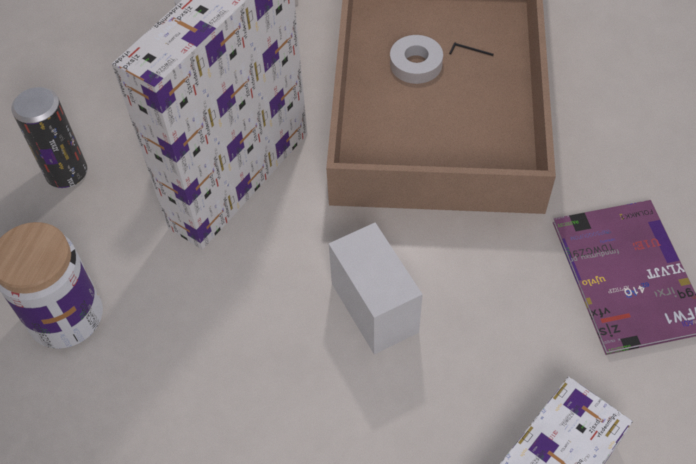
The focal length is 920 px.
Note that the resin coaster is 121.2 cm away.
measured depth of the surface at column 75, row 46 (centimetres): 126.9
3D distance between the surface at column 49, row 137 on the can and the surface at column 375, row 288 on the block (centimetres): 41.9
